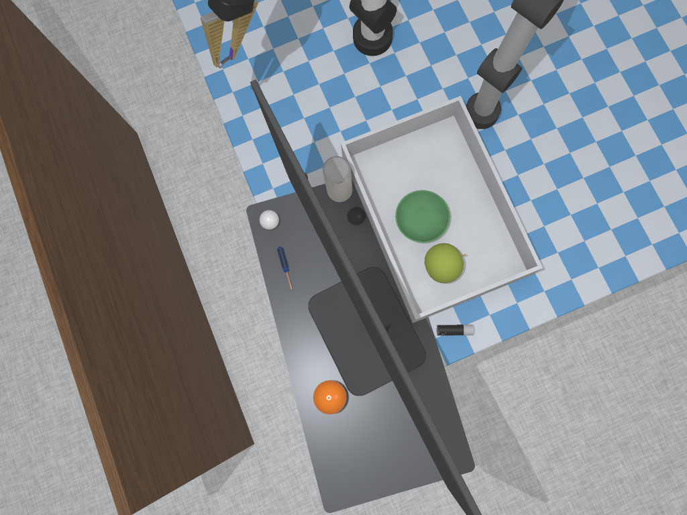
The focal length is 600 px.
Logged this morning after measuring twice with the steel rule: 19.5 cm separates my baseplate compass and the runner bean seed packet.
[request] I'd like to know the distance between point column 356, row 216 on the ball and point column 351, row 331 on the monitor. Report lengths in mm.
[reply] 230mm
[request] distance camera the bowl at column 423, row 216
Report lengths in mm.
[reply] 1236mm
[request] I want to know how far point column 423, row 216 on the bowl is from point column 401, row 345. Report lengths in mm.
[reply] 266mm
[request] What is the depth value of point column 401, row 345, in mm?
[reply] 1184mm
